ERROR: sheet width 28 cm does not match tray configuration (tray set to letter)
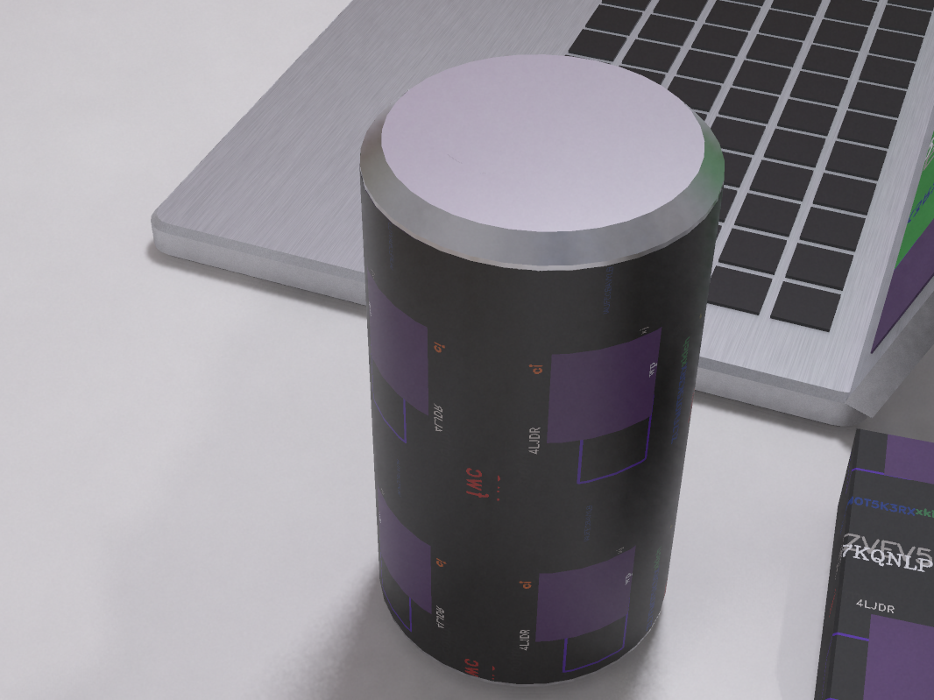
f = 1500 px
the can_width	6 cm
